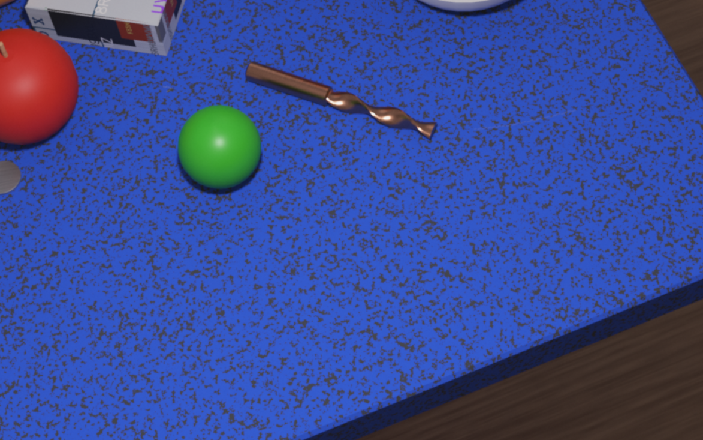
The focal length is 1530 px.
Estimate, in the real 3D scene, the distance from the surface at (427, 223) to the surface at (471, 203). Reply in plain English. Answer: I'd say 1 inch.
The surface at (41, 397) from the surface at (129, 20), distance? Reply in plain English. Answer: Roughly 8.2 inches.
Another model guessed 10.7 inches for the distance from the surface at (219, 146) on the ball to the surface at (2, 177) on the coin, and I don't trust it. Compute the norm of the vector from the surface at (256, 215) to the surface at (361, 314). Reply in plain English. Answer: I get 3.1 inches.
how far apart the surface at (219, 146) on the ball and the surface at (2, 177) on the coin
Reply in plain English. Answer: Somewhere around 5 inches.
